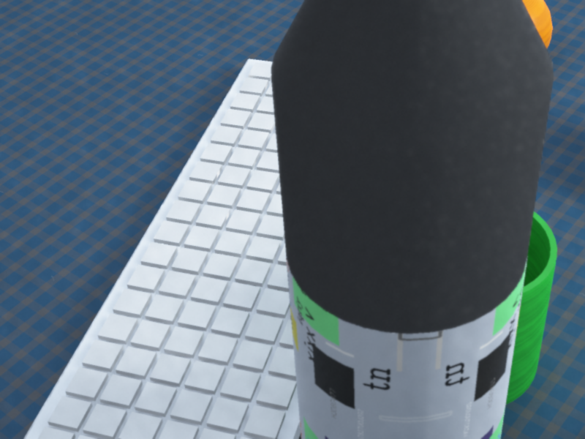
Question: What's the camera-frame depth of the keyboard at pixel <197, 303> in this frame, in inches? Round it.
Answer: I'd say 21 inches.

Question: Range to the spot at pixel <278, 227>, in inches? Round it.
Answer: Looks like 23 inches.

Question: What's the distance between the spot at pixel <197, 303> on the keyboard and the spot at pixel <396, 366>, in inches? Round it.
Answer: Around 8 inches.

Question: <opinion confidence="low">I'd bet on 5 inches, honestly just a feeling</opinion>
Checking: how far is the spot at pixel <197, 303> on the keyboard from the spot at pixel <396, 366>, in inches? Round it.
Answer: It comes to 8 inches.

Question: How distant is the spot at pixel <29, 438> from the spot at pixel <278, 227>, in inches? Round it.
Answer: Just about 7 inches.

